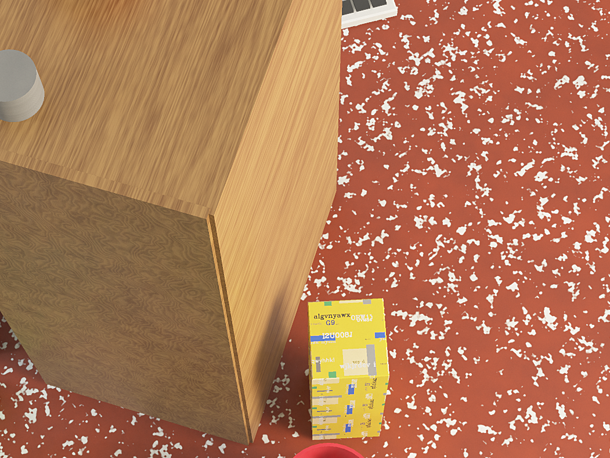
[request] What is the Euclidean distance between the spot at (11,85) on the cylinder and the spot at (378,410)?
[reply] 55 centimetres
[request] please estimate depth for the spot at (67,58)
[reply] 88.3 centimetres
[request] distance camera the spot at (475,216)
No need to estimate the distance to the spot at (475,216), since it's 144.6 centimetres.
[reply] 144.6 centimetres
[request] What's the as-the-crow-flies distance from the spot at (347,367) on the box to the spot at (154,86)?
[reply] 38.5 centimetres
